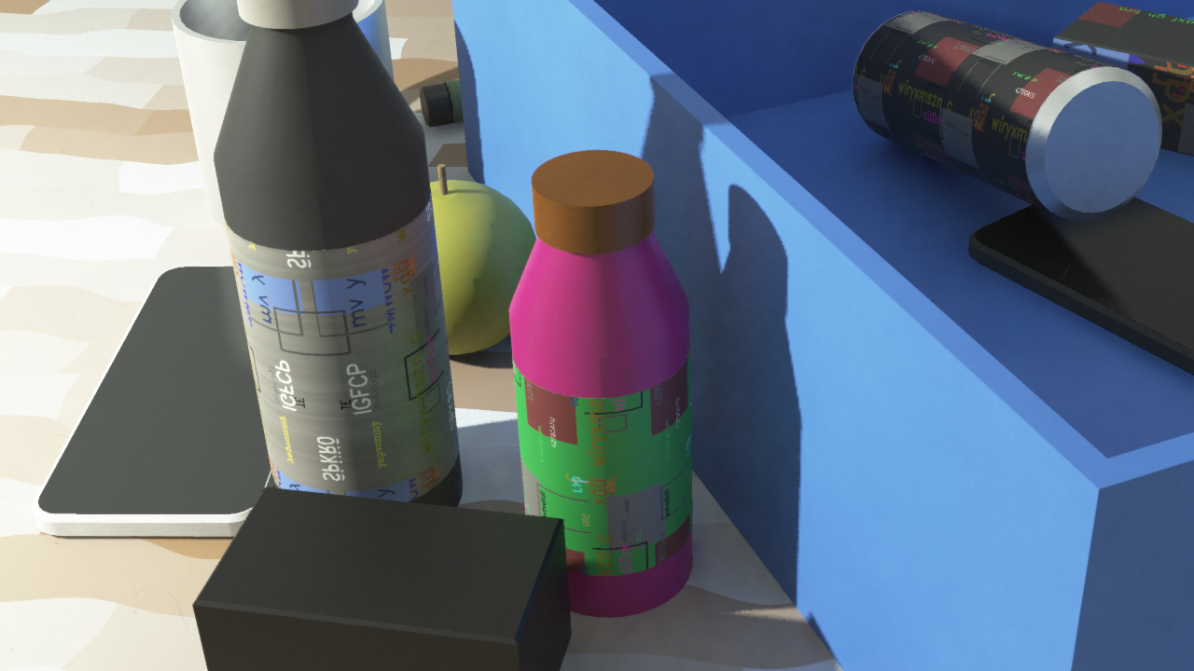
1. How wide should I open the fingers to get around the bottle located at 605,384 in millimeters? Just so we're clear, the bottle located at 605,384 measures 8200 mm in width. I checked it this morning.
About 45 mm, going by the photo. Is 8200 mm a typo?
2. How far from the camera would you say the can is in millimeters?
The can sits about 558 mm away.
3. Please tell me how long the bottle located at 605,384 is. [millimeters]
I'd say 128 mm.
